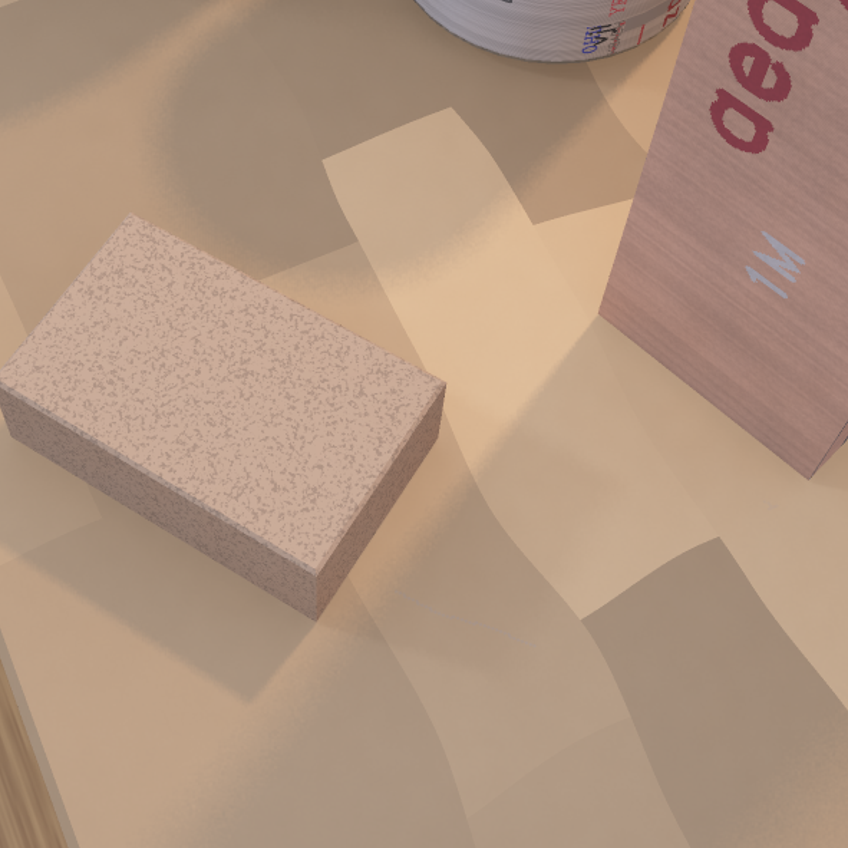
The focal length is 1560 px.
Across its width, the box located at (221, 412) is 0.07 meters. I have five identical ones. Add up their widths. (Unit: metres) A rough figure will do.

0.35 meters

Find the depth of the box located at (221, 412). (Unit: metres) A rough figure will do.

0.41 meters

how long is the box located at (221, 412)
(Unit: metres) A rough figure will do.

0.11 meters

